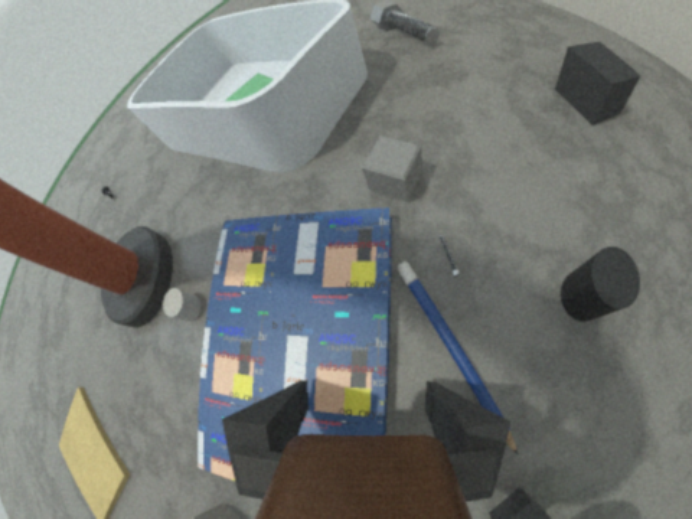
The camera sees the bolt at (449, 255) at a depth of 17.3 cm.
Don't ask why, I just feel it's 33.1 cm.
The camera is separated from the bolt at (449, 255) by 17.3 cm.
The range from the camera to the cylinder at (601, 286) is 10.9 cm.
